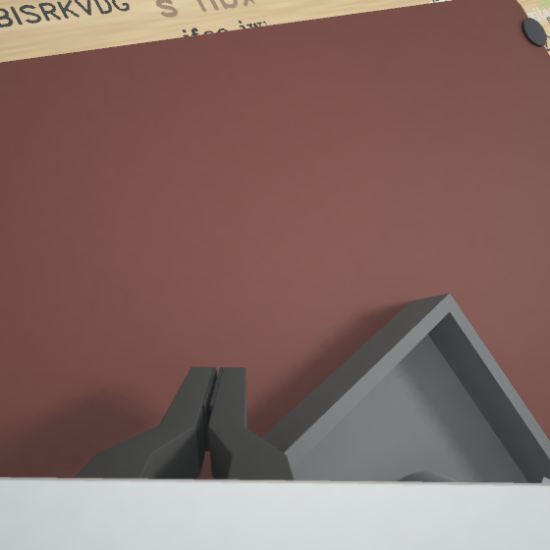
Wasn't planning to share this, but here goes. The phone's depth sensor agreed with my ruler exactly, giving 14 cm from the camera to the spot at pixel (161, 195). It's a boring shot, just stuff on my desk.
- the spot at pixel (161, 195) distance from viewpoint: 14 cm
